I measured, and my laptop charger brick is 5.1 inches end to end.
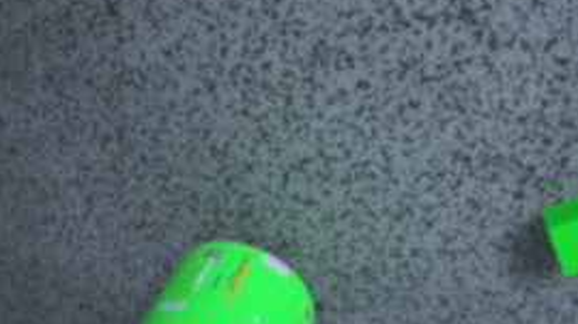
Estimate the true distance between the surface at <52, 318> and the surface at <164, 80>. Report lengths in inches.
7.3 inches.

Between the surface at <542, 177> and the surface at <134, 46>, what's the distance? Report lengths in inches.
6.3 inches.

